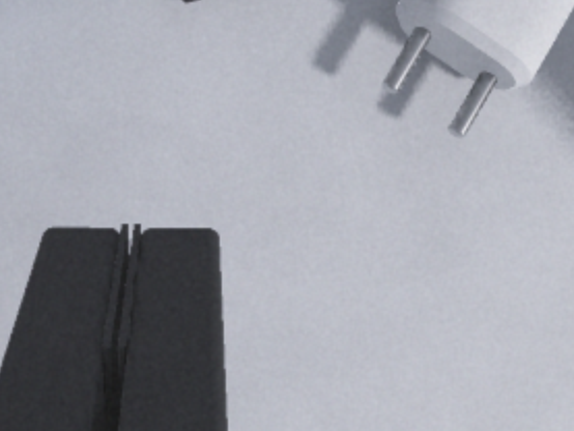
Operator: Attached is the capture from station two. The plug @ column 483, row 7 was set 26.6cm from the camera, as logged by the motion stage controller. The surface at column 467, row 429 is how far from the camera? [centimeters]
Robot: Approximately 30.1 cm.
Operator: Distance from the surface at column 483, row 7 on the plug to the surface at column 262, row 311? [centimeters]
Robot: Approximately 11.1 cm.
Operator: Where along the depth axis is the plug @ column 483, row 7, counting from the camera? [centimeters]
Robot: 26.6 cm.
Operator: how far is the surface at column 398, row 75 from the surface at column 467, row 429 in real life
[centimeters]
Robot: Approximately 11.5 cm.
